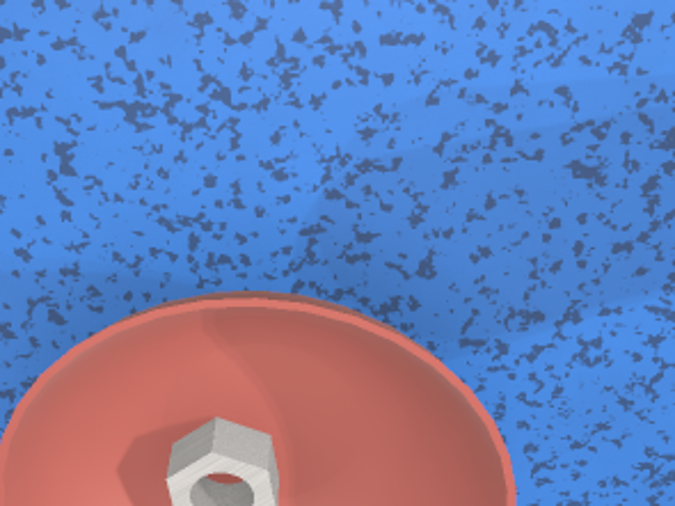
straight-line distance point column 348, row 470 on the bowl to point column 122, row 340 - 0.112 metres
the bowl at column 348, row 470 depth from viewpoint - 0.448 metres
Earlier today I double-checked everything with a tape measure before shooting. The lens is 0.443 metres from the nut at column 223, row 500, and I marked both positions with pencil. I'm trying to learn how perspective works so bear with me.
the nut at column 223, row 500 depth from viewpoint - 0.443 metres
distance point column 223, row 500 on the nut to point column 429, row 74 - 0.187 metres
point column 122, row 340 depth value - 0.39 metres
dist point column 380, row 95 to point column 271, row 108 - 0.036 metres
